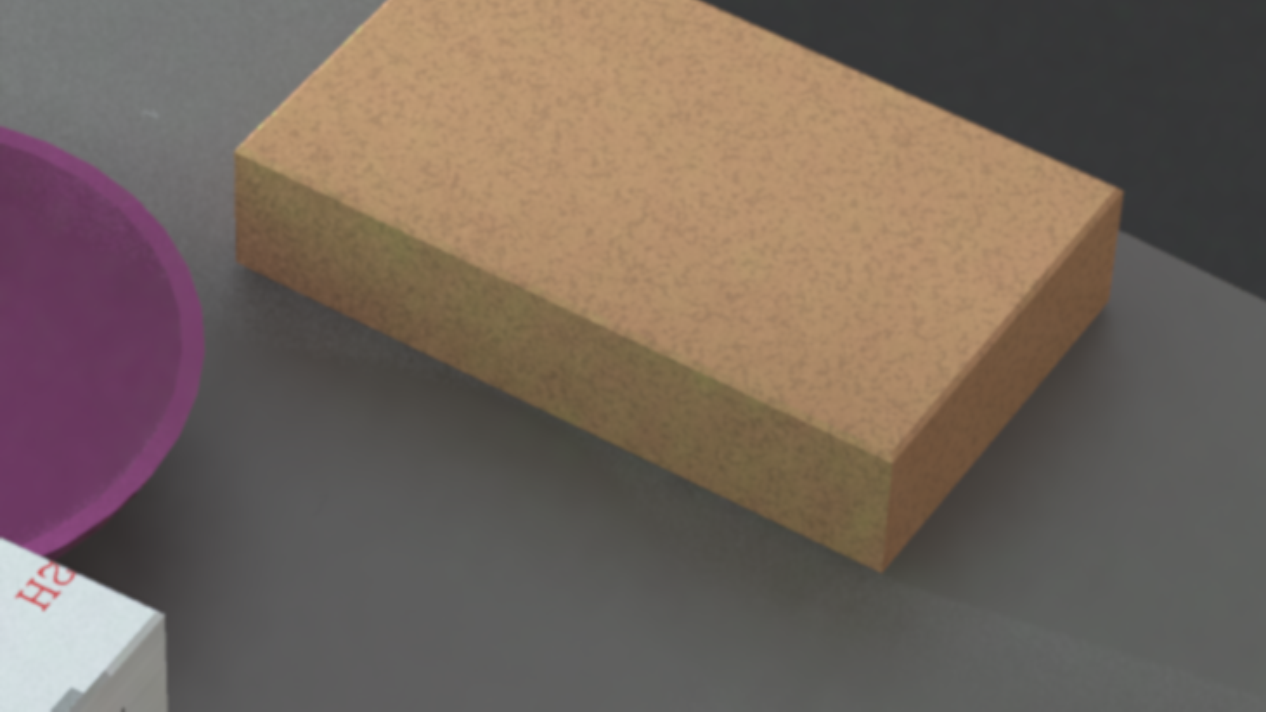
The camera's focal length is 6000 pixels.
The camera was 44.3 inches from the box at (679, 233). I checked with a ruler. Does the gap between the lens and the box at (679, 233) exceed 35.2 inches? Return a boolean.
true

